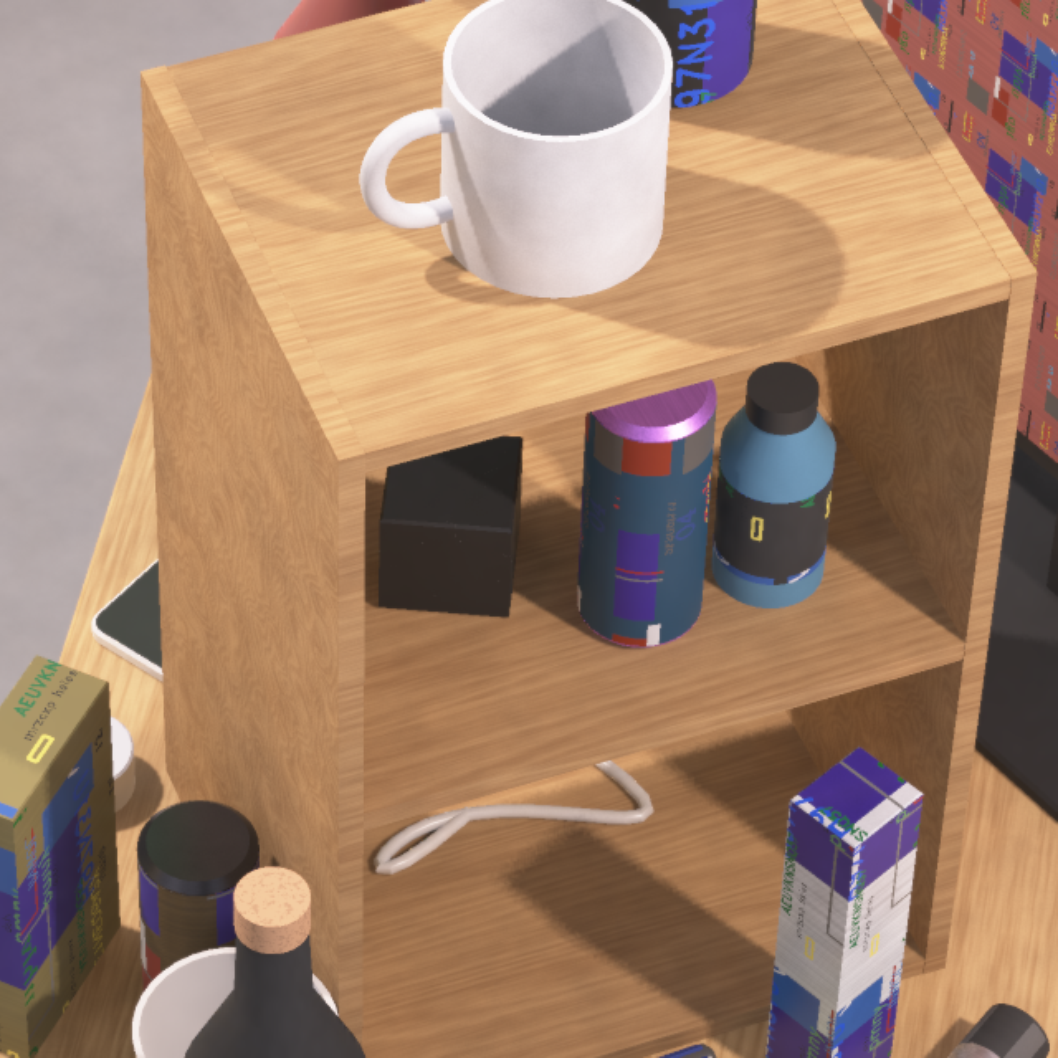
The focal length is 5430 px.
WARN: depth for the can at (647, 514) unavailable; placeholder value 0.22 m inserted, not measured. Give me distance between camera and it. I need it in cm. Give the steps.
Real size ~ 5.2 cm
Edges: (582, 508), (707, 515)
Size in the image = sqrt((707 - 582)**2 + (515 - 508)**2) = 125 px
Distance = focal length * real size / size in the image = 5430 * 5.2 / 125 = 225.9 cm
